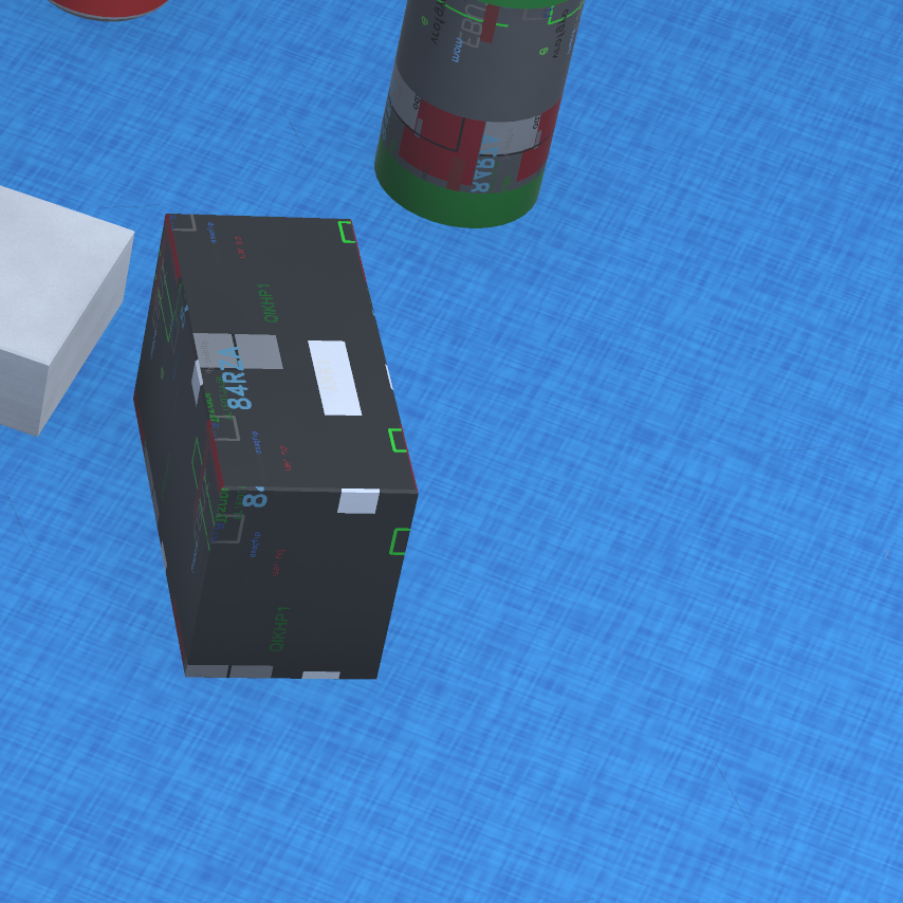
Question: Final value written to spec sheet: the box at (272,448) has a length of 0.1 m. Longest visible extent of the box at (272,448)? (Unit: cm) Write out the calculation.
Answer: Real size ≈ 10.0 cm (from the question)
Answer: 10.0 cm
